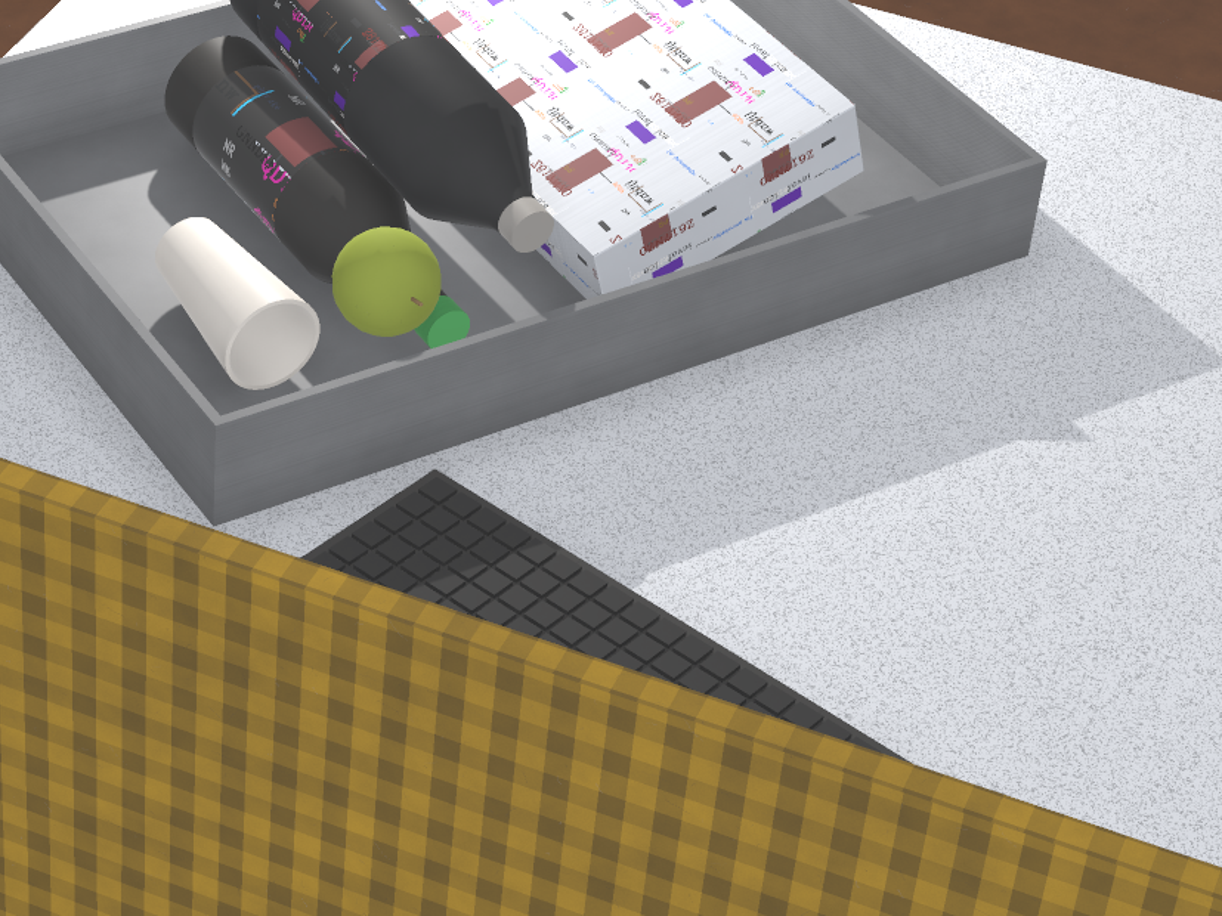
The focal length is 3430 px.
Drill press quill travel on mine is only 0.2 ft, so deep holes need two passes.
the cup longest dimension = 0.4 ft
